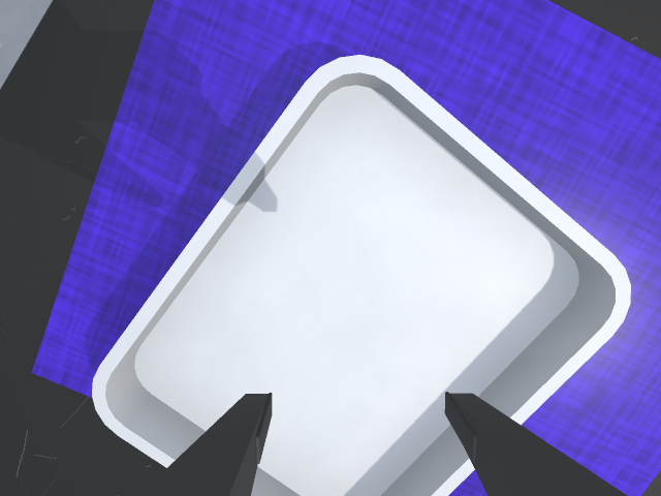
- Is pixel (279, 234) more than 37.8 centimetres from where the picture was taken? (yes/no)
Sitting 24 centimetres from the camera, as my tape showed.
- no
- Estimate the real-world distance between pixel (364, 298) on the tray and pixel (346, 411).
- I get 7.8 centimetres.
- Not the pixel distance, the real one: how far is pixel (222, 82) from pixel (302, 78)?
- 4.4 centimetres
